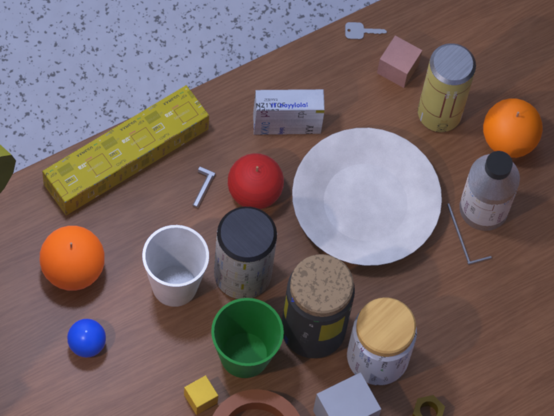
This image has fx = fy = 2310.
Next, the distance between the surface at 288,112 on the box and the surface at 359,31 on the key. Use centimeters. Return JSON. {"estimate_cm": 17}
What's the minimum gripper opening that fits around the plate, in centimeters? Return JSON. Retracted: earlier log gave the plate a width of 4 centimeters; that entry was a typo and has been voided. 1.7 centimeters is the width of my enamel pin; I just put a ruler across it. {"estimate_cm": 17}
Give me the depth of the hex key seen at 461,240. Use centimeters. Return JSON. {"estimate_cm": 267}
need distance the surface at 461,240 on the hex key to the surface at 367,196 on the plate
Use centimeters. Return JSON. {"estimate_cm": 12}
